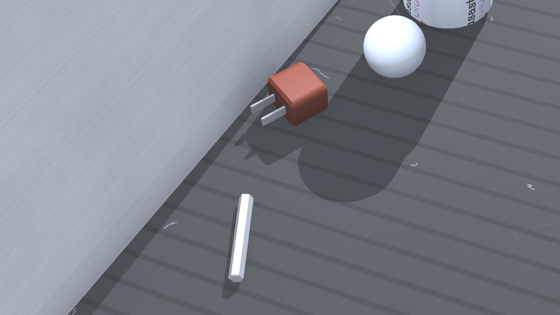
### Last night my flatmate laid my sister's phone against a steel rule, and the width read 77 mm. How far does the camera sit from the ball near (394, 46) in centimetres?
70.1 centimetres.

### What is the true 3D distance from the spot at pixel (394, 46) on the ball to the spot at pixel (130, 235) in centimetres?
20 centimetres.

